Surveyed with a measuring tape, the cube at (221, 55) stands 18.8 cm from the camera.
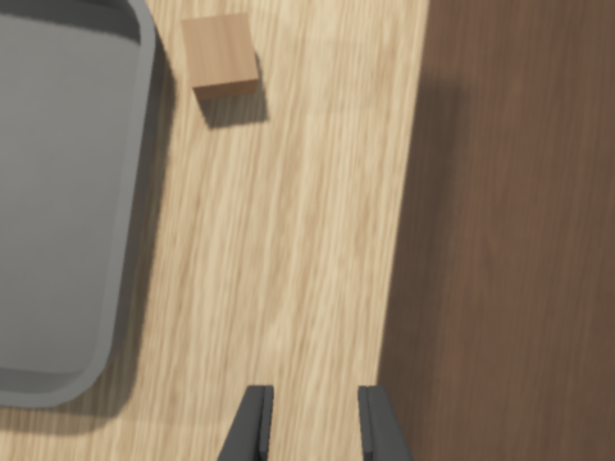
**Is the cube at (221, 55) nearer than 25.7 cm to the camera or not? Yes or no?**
yes

